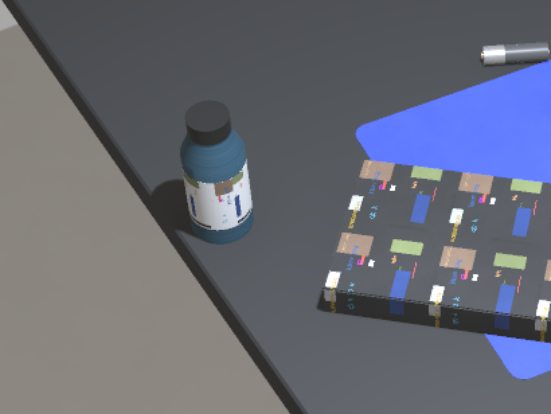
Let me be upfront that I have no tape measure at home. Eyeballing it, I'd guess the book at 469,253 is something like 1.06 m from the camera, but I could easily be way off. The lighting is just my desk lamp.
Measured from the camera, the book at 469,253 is 1.22 m away.
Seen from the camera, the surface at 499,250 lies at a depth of 1.22 m.
